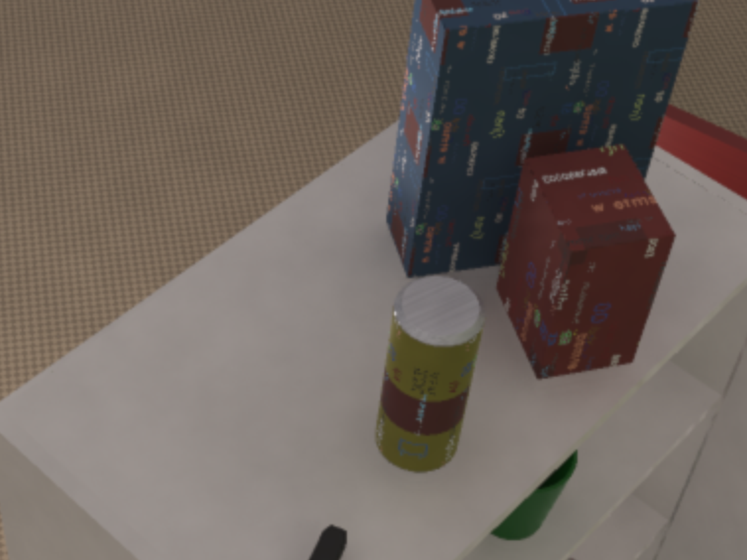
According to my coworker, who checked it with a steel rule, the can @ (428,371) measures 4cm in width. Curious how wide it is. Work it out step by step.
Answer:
Physical size = 4.0 cm (as stated)
So the width is 4.0 cm.
